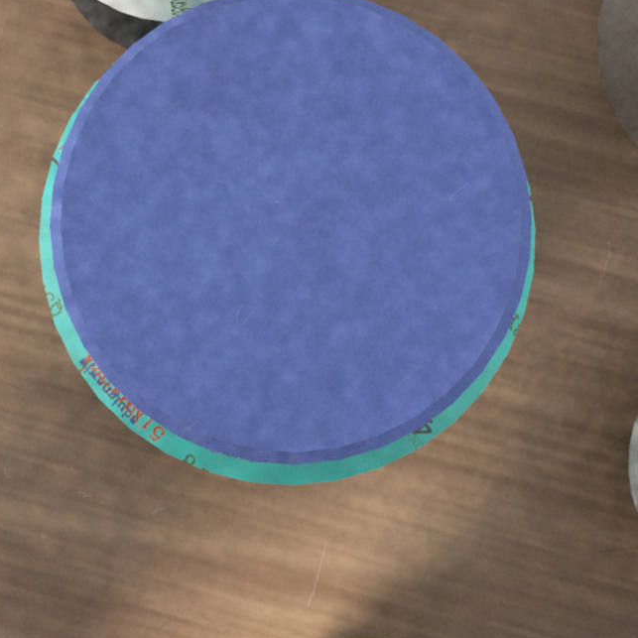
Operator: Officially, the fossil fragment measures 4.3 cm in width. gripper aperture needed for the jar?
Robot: Something like 8.5 cm.
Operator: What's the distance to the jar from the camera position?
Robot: Estimated at 31.2 cm.
